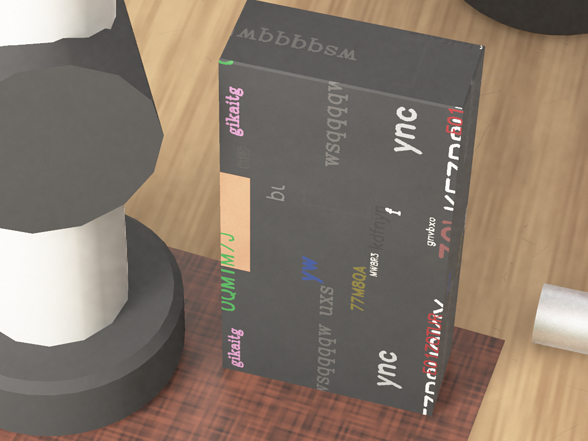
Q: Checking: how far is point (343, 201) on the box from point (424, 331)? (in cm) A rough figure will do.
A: Looks like 7 cm.
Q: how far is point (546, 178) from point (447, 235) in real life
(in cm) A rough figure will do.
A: About 19 cm, straight-line.
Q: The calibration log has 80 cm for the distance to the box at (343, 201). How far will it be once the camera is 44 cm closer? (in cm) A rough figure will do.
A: Going by the figure you gave, it's 36 cm.
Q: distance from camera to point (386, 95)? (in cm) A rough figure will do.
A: It's 75 cm away.
